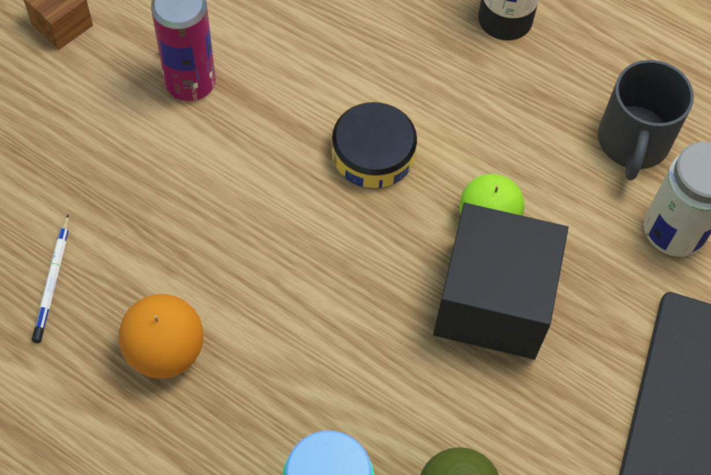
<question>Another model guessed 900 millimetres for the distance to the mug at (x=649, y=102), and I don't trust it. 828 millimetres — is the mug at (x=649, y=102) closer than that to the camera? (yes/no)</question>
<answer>No.</answer>
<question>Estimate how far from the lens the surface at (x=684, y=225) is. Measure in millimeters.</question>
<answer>Approx. 1162 millimetres.</answer>
